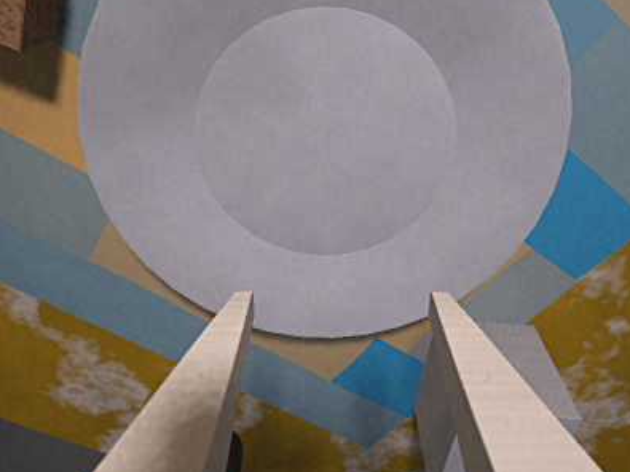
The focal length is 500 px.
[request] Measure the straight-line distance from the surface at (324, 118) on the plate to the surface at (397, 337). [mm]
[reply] 169
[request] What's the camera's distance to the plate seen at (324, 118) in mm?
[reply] 263
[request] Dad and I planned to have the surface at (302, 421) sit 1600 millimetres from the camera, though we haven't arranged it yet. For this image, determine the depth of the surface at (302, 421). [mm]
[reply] 406
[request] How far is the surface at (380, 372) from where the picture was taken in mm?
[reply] 372
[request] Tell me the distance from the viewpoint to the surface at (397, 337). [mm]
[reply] 353
